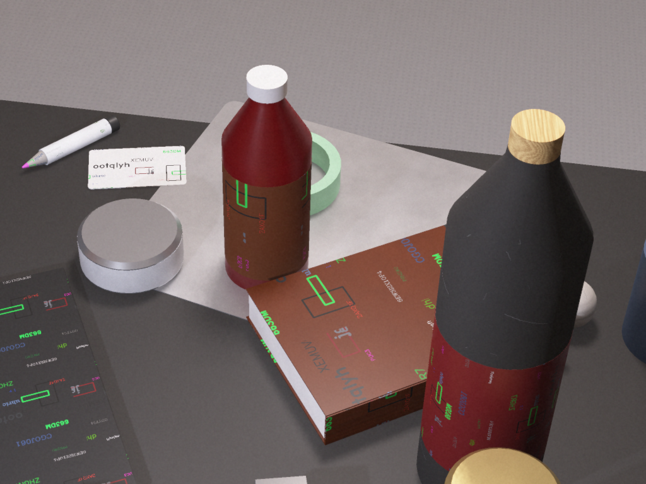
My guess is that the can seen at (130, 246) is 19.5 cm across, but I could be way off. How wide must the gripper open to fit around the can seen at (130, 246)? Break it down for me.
Depth ≈ 106.2 cm
Endpoints: (79, 251), (182, 240)
Size in pixels = √((182 − 79)² + (251 − 240)²) = 104 px
Focal length ≈ 1320 px
Physical size = depth × size in pixels / focal length = 106.2 × 104 / 1320 = 8.4 cm
